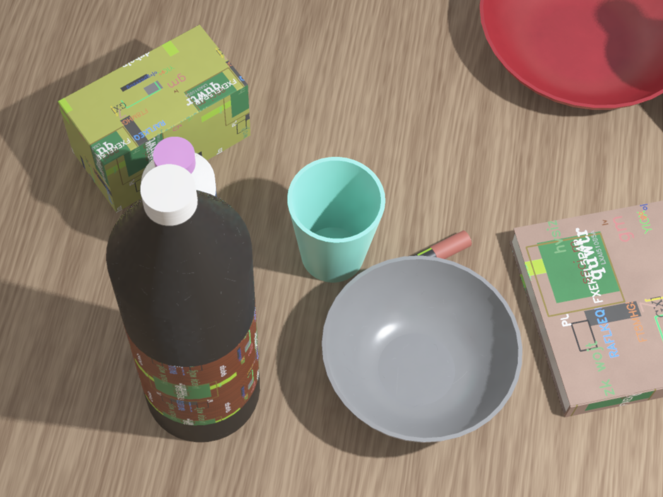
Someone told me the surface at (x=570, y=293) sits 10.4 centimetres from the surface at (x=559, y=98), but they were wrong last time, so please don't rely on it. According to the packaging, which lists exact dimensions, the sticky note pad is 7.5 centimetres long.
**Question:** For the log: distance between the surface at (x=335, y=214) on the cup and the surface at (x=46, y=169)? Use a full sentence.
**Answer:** Taking depth into account, the surface at (x=335, y=214) on the cup and the surface at (x=46, y=169) are 24.6 centimetres apart.

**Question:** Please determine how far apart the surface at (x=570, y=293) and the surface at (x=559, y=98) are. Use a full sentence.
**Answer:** The 3D distance between the surface at (x=570, y=293) and the surface at (x=559, y=98) comes to 17 centimetres.

